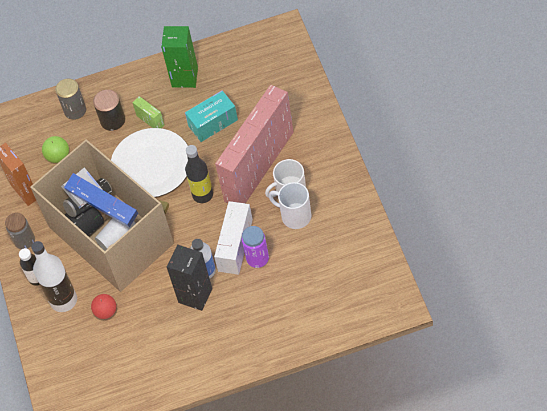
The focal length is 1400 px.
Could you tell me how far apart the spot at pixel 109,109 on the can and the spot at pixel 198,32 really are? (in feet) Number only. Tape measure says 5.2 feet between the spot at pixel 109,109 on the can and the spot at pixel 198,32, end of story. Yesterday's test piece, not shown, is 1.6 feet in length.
5.2
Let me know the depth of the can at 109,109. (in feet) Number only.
17.9
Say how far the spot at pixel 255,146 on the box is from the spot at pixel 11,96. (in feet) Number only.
6.8
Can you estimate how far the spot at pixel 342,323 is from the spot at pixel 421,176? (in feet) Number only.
5
